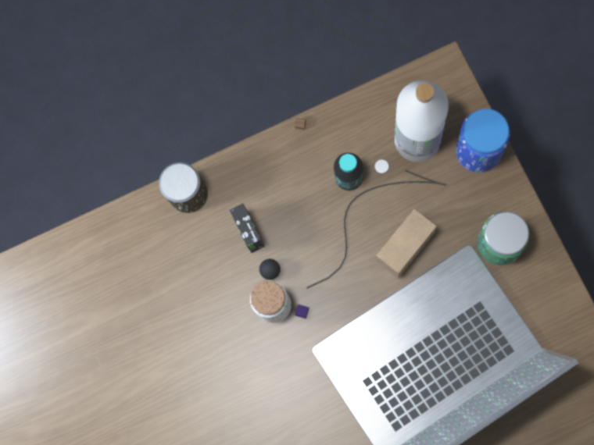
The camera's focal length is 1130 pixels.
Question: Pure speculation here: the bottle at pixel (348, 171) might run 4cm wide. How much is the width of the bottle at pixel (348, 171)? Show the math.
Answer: Distance ≈ 206.0 cm
Opposite edges: (334, 171), (363, 171)
Apparent span = 363 - 334 = 29 px
True span = distance · apparent span / focal length = 206.0 · 29 / 1130 = 5.3 cm
